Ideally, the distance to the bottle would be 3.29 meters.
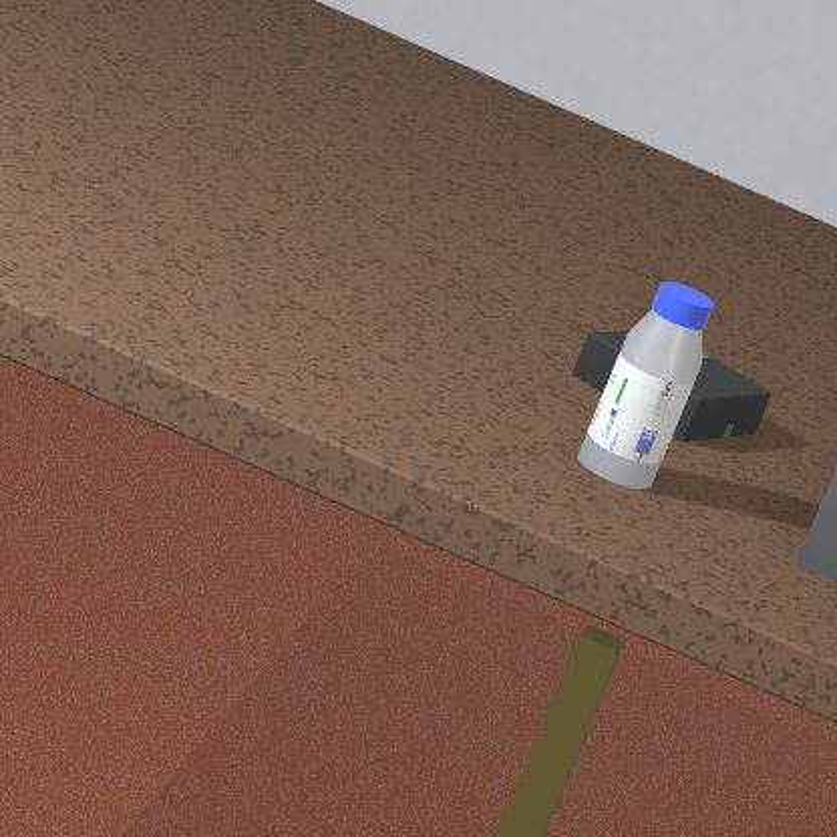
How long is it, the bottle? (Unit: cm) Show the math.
Distance from the camera: about 251.8 cm
Edges: (611, 479), (689, 289)
Size in the image = sqrt((689 - 611)^2 + (479 - 289)^2) = 205 px
Focal length: about 4810 px
Real size = distance from the camera * size in the image / focal length = 251.8 * 205 / 4810 = 10.7 cm
